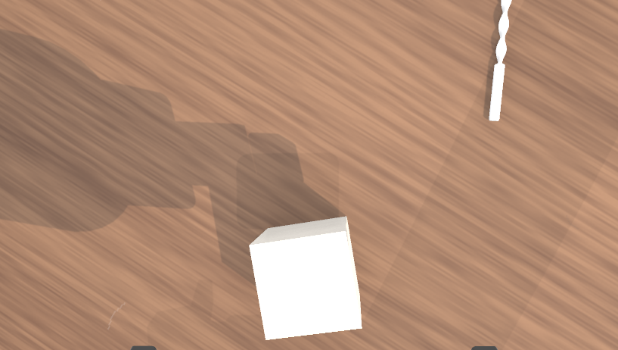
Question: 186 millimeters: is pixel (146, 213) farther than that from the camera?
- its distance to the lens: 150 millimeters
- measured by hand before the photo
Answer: no

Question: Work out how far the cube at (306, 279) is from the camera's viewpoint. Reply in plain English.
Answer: 117 millimeters from the camera.

